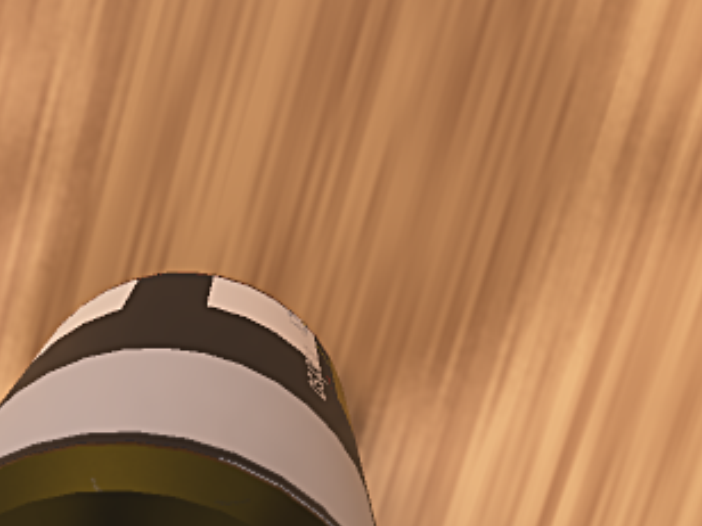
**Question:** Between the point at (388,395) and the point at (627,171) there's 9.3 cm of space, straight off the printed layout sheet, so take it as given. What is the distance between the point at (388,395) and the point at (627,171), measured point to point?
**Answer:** From what you told me, 9.3 cm.

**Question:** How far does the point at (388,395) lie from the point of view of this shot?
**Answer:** Depth: 29.6 cm.

